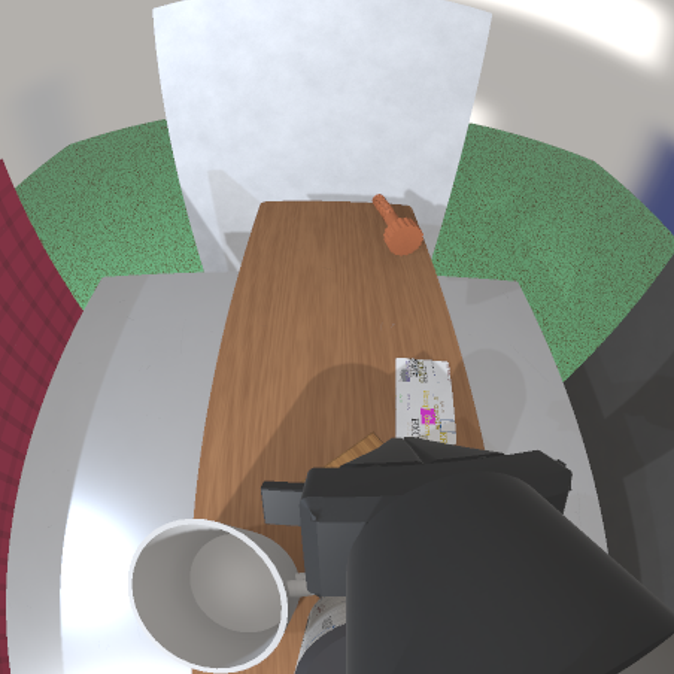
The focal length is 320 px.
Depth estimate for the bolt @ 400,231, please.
Around 0.371 m
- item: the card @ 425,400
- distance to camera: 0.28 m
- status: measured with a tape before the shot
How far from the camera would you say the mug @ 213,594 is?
Around 0.171 m
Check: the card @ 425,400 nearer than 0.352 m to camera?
Yes
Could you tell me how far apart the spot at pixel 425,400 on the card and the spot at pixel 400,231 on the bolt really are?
Around 0.205 m
